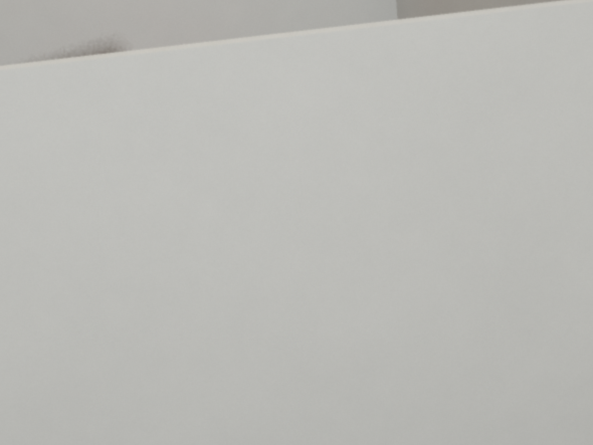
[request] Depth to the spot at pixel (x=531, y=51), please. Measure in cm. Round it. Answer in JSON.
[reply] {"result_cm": 22}
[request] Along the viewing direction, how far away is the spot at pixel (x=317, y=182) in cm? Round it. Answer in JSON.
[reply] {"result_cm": 23}
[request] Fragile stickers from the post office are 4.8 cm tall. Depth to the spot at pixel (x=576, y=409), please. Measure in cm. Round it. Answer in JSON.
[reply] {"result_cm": 25}
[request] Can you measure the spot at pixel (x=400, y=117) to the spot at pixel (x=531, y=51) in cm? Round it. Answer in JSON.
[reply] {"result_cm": 3}
